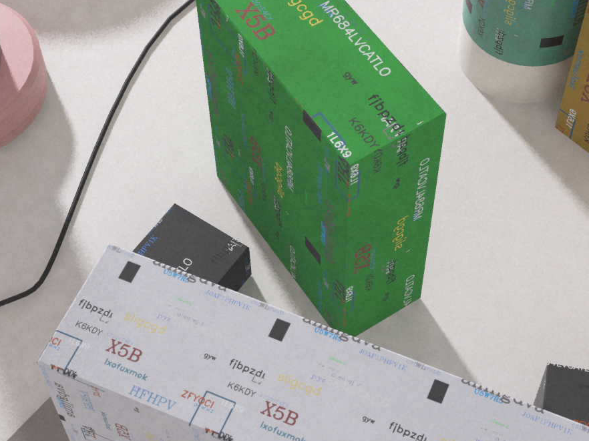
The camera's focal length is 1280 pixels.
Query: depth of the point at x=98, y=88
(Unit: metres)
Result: 0.883 metres
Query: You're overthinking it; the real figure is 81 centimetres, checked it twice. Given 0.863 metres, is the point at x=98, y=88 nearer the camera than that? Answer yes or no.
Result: yes
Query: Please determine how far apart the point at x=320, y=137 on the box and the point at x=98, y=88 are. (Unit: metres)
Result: 0.274 metres
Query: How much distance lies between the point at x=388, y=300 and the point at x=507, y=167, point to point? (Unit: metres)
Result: 0.13 metres
